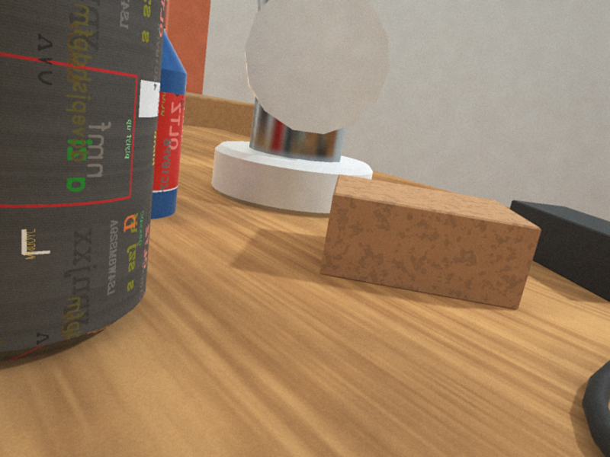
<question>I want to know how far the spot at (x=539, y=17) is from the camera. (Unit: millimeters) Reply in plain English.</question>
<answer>Around 2312 mm.</answer>
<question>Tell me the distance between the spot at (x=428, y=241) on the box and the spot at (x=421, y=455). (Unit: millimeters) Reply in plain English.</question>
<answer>Roughly 108 mm in a straight line.</answer>
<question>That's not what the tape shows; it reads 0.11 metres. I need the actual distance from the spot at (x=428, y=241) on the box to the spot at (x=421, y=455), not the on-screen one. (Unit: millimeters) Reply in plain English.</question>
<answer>110 mm, as you mentioned.</answer>
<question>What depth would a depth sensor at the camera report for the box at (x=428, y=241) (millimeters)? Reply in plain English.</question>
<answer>203 mm.</answer>
